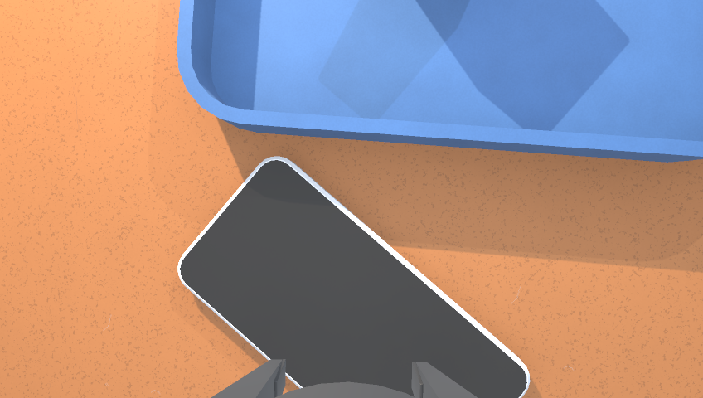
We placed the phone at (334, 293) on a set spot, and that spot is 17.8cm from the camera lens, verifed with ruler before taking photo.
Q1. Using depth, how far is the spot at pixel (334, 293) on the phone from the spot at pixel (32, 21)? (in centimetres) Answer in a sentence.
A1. I get 20.1cm.

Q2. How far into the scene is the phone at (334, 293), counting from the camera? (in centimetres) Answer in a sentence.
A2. The camera is 17.8cm from the phone at (334, 293).

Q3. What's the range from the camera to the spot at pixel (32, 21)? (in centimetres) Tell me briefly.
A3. 19.2cm from the camera.

